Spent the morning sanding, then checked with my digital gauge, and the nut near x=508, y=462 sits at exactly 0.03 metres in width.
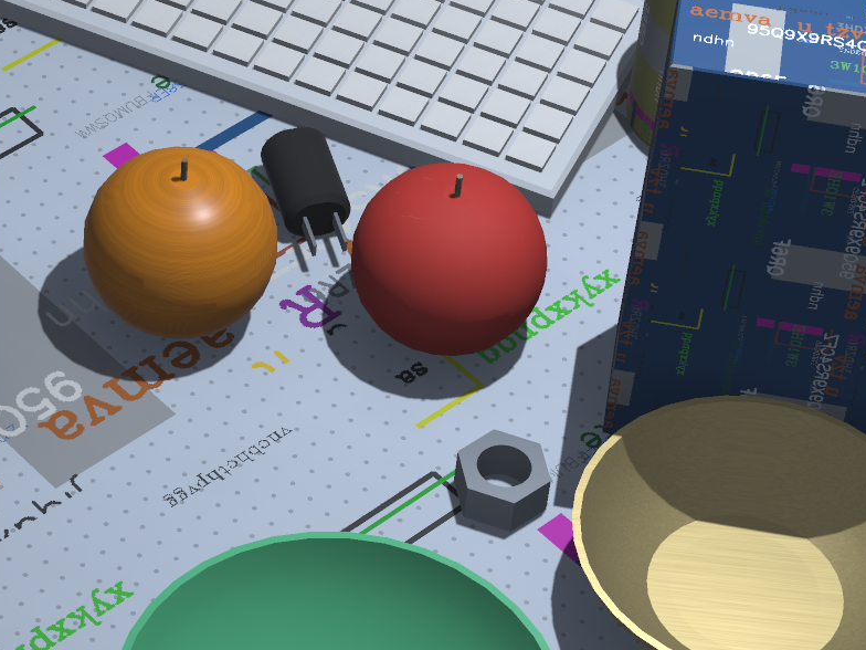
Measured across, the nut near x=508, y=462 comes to 0.03 metres.
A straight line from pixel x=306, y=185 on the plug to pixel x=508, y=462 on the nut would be 0.13 metres long.
